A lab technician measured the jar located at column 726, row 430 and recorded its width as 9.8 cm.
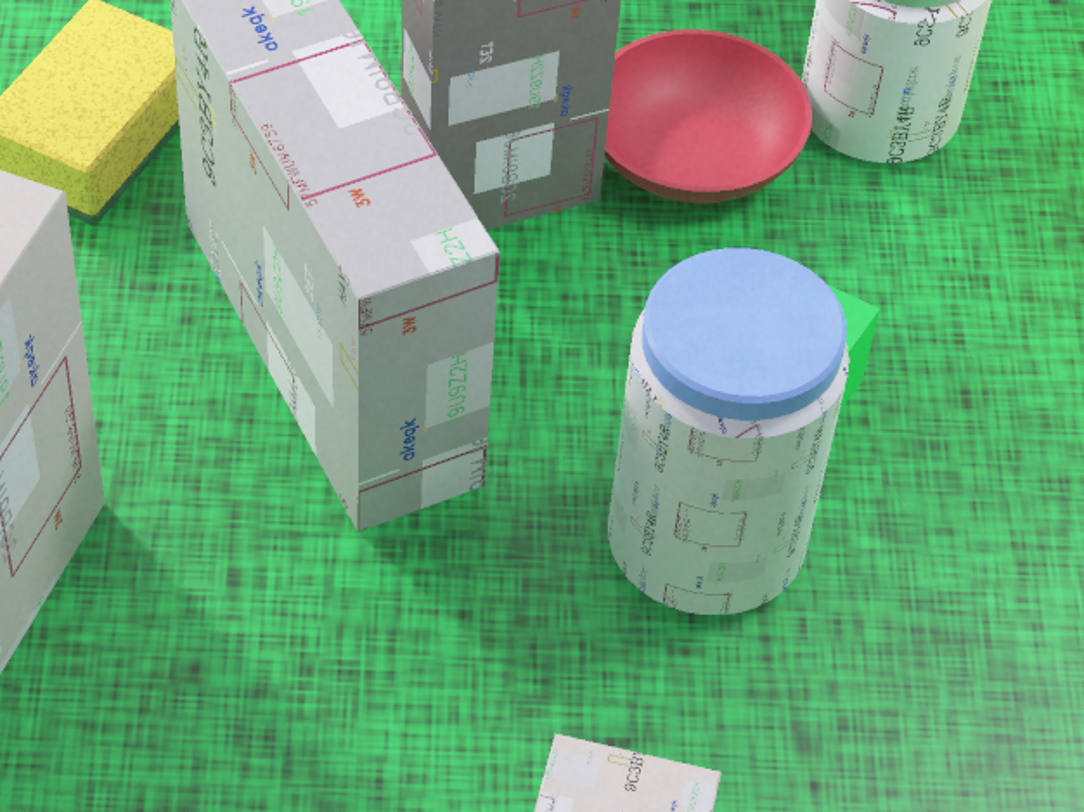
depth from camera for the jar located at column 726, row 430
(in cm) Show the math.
True size ≈ 9.8 cm (from the question)
Edge pixels: (622, 416), (830, 446)
Apparent size = √((830 - 622)² + (446 - 416)²) = 210 px
Focal length ≈ 2720 px
Distance from the camera = focal length × true size / apparent size = 2720 × 9.8 / 210 = 126.9 cm
